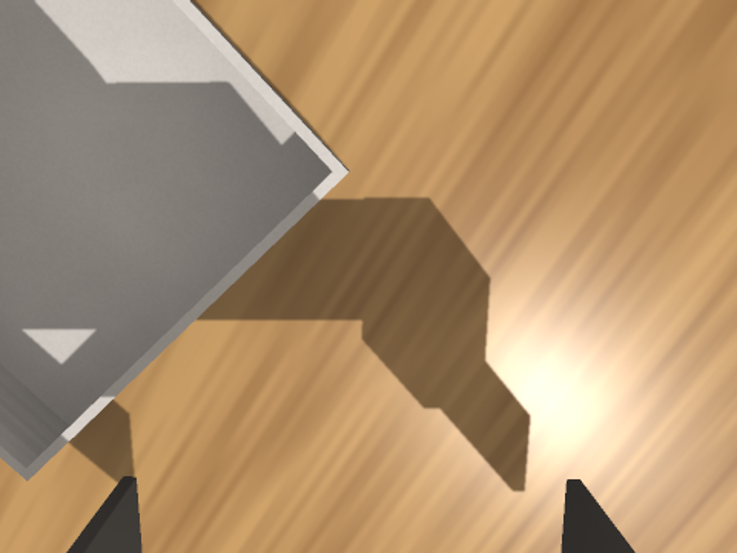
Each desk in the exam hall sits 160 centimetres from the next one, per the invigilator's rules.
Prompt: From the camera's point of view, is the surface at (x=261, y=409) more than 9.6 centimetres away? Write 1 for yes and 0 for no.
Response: 1

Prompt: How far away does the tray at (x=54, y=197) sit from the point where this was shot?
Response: approx. 11.8 centimetres

